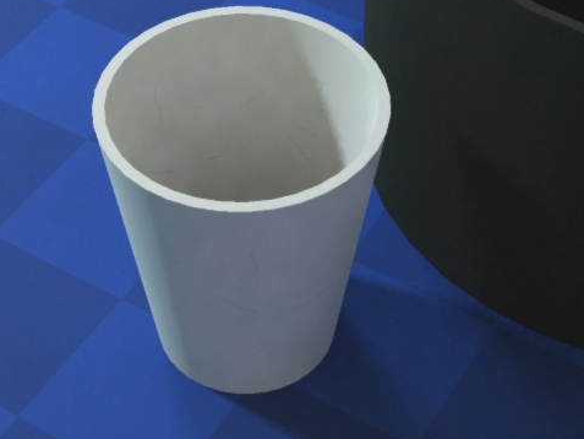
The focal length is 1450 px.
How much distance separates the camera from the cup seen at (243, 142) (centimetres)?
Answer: 41.3 centimetres, roughly.
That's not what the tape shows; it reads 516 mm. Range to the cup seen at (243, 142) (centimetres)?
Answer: The camera is 51.6 centimetres from the cup seen at (243, 142).
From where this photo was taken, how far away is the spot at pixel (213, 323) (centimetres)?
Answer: The depth is 47.5 centimetres.
